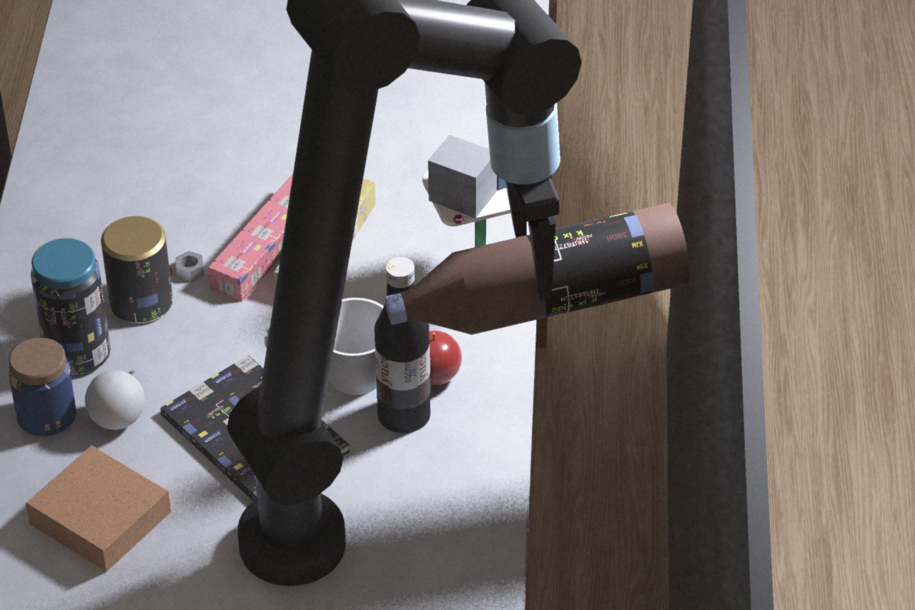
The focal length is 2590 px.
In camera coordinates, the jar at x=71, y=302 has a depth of 9.4 ft.
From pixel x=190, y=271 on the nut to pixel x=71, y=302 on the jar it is 0.7 ft.
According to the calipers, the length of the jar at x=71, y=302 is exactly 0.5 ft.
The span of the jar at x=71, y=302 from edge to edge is 0.2 ft.
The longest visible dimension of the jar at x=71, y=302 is 0.5 ft.
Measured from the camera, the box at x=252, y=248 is 9.4 ft away.
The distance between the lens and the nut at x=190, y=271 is 9.4 ft.
